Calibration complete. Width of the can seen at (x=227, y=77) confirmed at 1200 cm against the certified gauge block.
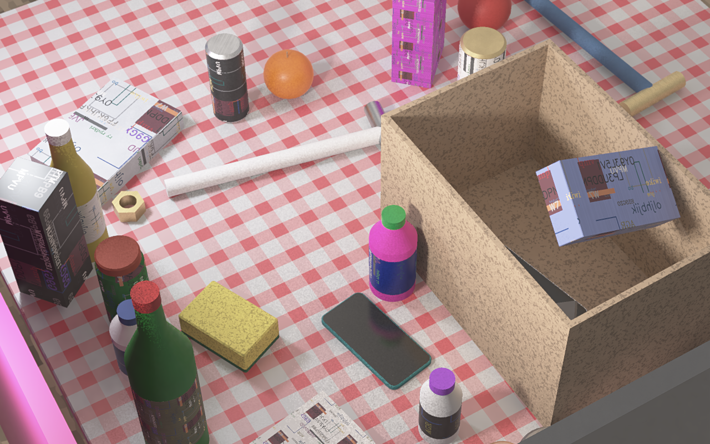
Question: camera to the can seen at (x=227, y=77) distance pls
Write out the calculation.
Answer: 1200 cm can't be right, so I'll go by the picture.
Actual span ≈ 5.2 cm
Edge pixels: (209, 79), (245, 76)
Span in the image = √((245 − 209)² + (79 − 76)²) = 36 px
Focal length ≈ 1320 px
Distance from the camera = focal length × actual span ÷ span in the image = 1320 × 5.2 ÷ 36 = 190.7 cm
